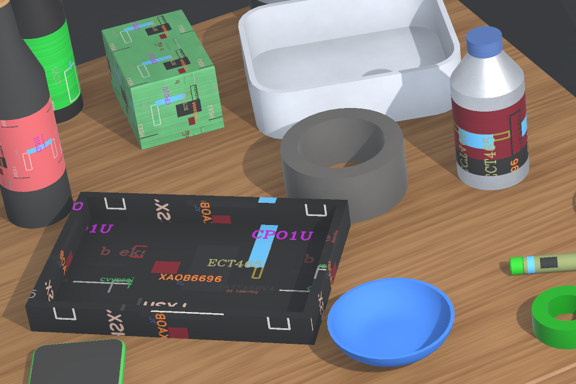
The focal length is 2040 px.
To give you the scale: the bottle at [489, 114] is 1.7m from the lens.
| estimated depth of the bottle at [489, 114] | 1.7m |
